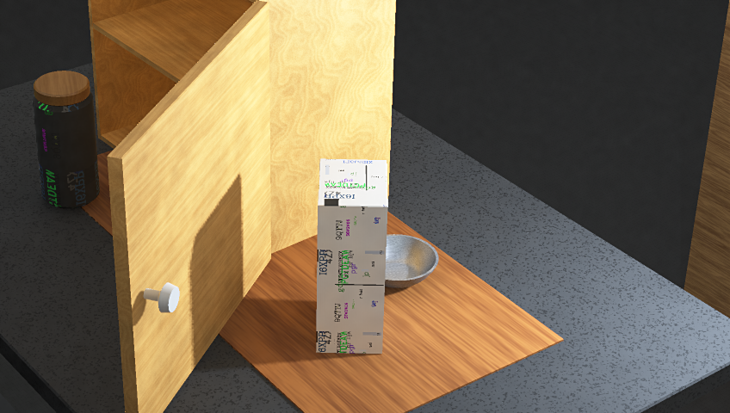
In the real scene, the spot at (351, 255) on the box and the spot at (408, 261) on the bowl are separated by 0.2 m, point to point.
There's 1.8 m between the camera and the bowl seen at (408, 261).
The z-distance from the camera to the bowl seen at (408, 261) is 1.8 m.
